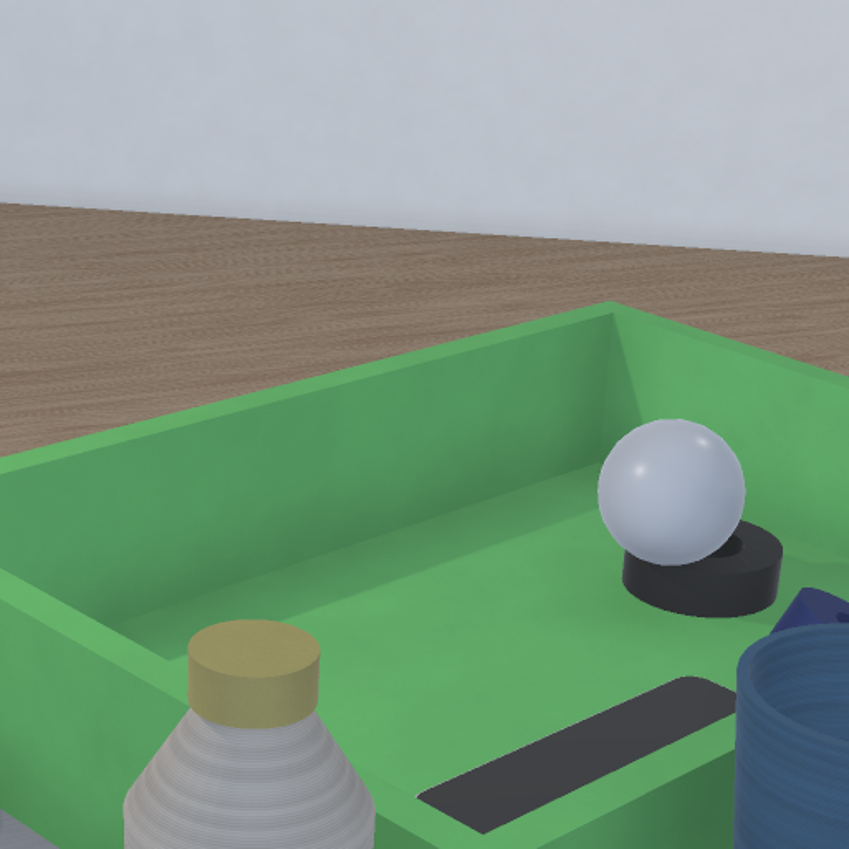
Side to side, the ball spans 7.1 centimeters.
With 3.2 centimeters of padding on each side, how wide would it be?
It works out to 13.5 centimeters.
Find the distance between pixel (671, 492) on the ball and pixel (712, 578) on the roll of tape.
As the crow flies, pixel (671, 492) on the ball to pixel (712, 578) on the roll of tape is 6.3 centimeters.
